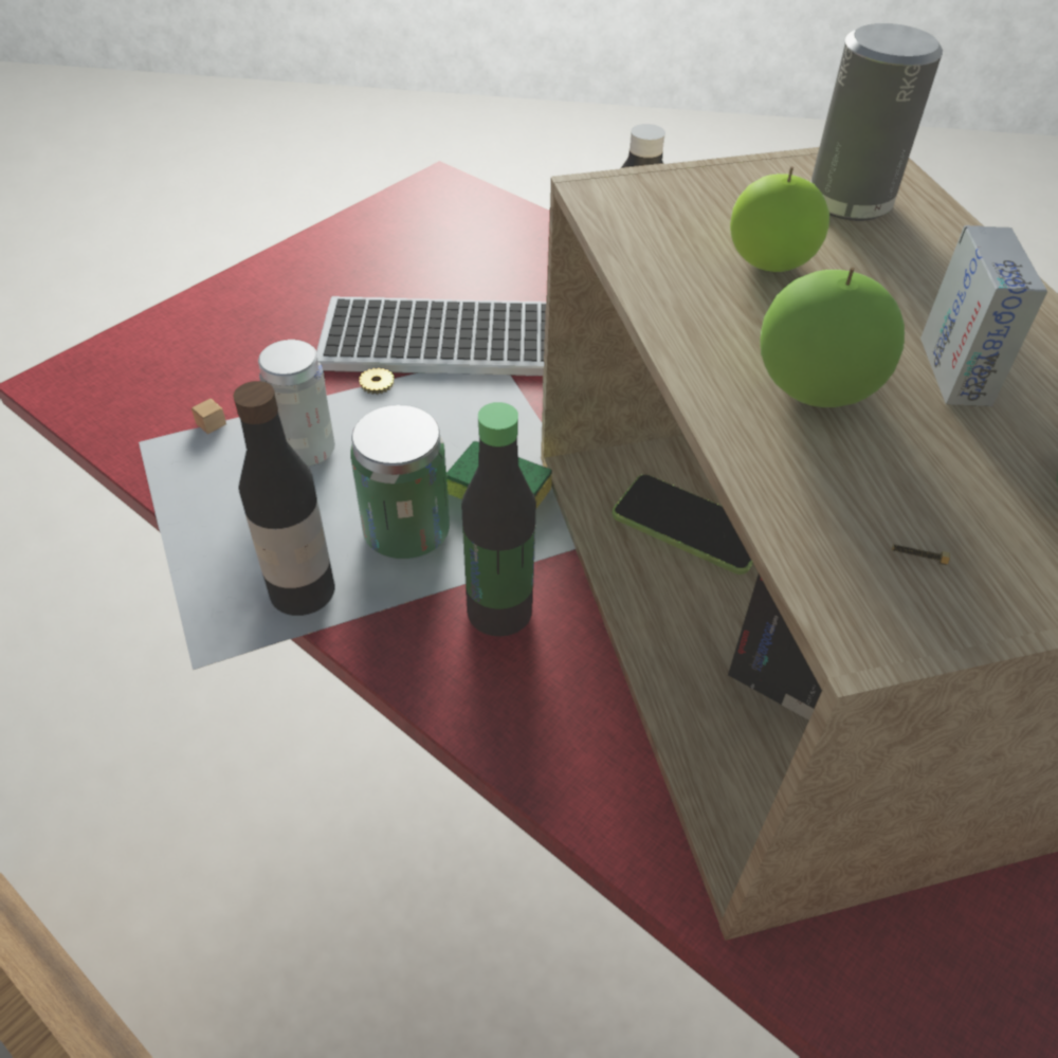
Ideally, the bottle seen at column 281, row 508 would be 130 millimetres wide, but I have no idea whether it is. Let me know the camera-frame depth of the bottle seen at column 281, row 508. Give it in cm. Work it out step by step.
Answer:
Physical span ≈ 5.7 cm
Edge pixels: (243, 506), (314, 489)
Span in pixels = √((314 - 243)² + (506 - 489)²) = 73 px
Focal length ≈ 960 px
Distance = focal length × physical span / span in pixels = 960 × 5.7 / 73 = 75.0 cm
